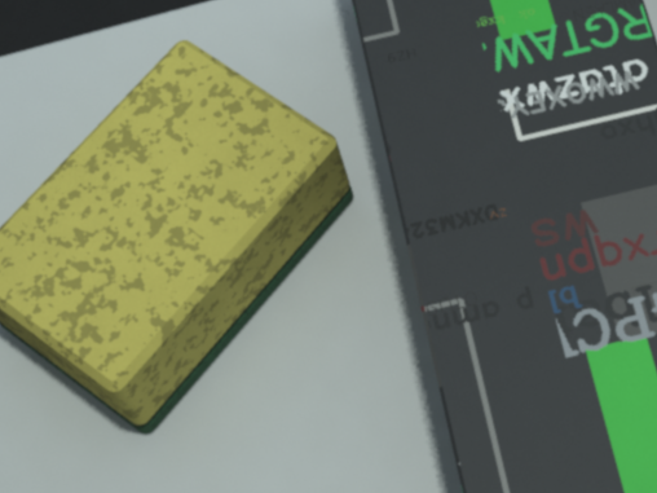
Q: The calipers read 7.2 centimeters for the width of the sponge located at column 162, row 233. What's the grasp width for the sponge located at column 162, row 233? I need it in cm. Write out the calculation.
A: Physical span ≈ 7.2 cm (from the question)
There's nothing to calculate: the width is 7.2 cm.
